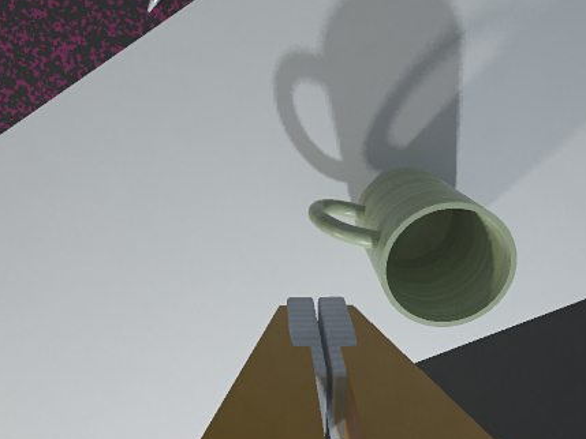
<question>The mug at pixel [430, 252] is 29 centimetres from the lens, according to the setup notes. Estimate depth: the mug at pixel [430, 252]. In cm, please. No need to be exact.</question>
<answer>It's 29 centimetres.</answer>
